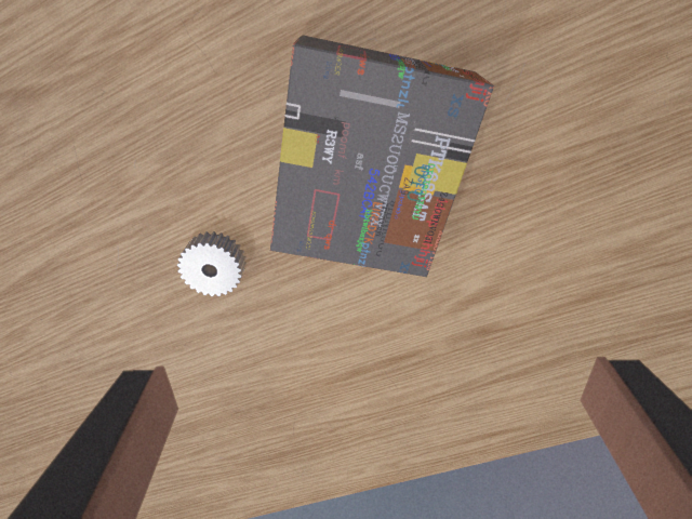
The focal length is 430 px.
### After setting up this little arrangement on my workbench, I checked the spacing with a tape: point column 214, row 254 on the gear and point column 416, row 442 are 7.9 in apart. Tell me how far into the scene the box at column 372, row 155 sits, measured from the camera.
6.6 in

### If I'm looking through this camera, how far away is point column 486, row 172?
7.9 in

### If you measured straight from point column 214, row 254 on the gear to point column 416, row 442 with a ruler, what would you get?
7.9 in

